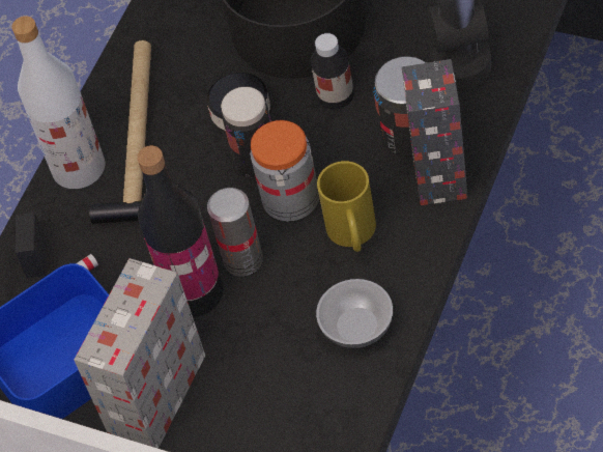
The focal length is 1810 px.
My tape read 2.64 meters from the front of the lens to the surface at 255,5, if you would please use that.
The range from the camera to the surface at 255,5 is 2.64 meters.
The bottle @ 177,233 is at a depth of 2.2 meters.
